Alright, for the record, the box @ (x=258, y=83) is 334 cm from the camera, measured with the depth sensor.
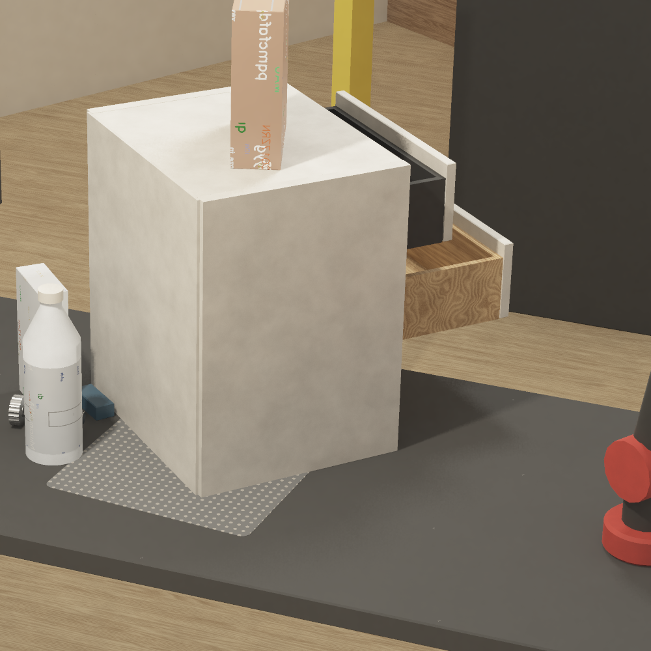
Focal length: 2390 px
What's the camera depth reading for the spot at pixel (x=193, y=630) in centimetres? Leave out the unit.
495

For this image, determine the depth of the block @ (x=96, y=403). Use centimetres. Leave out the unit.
369

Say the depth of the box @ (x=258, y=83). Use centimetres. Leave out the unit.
334

